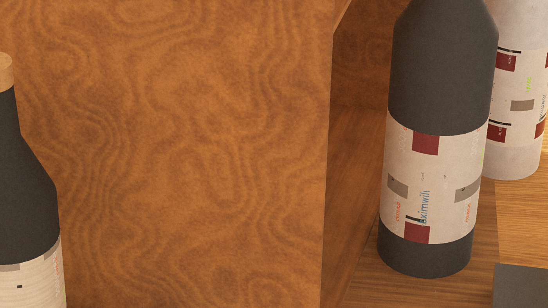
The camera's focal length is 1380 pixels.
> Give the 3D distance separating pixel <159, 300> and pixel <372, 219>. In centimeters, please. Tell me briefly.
The distance is about 25.9 cm.
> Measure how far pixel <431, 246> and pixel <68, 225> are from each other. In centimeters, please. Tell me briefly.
Somewhere around 32.5 cm.
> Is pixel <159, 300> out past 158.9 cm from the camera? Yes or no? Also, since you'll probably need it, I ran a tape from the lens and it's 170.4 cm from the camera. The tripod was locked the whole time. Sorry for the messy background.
yes
